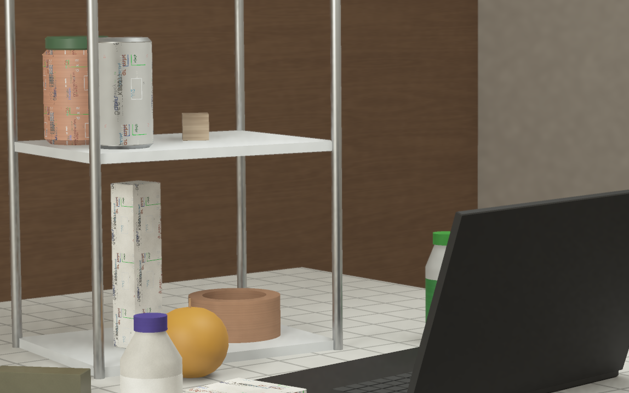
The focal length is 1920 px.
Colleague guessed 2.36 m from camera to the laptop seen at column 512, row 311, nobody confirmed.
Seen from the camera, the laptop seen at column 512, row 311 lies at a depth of 1.87 m.
